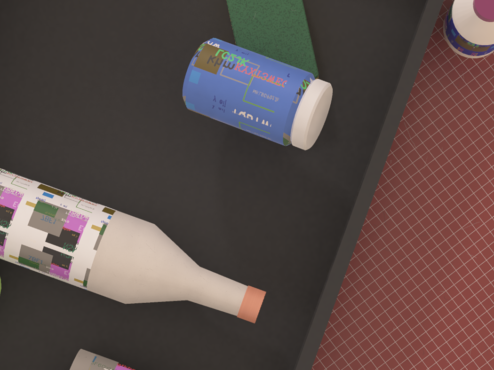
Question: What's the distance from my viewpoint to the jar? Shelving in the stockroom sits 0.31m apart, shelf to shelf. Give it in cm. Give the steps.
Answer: True span ≈ 6.6 cm
Endpoints: (243, 129), (270, 58)
Apparent span = √((270 - 243)² + (129 - 58)²) = 76 px
Focal length ≈ 1550 px
Distance from the camera = focal length × true span / apparent span = 1550 × 6.6 / 76 = 134.6 cm
